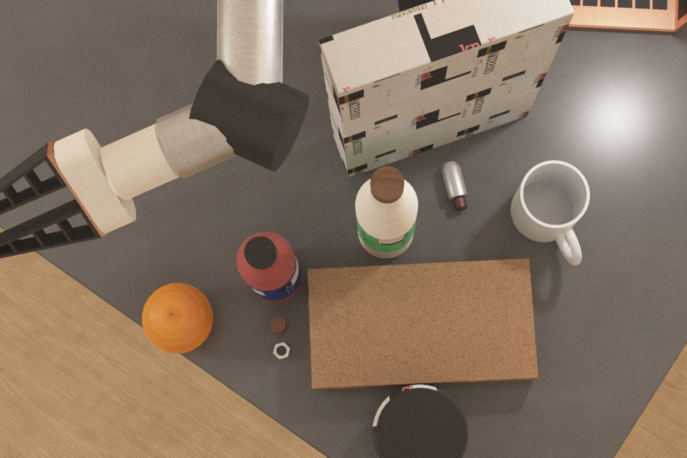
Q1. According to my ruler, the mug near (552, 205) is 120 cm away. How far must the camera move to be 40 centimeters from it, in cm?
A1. 80 centimeters.

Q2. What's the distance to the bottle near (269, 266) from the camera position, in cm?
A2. 104.9 centimeters.

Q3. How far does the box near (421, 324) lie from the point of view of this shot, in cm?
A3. 115 centimeters.

